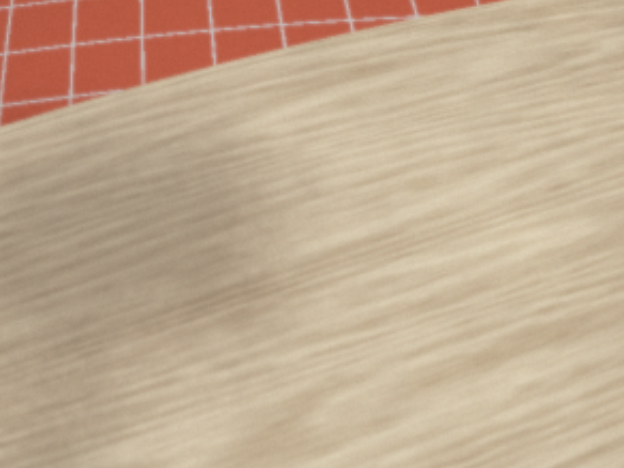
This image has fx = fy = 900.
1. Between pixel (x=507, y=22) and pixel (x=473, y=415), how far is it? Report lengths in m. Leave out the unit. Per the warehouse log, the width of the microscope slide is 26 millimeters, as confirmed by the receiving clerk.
0.116
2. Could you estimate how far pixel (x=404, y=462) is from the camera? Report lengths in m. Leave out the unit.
0.171
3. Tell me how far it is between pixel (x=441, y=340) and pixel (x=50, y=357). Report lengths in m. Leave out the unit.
0.082
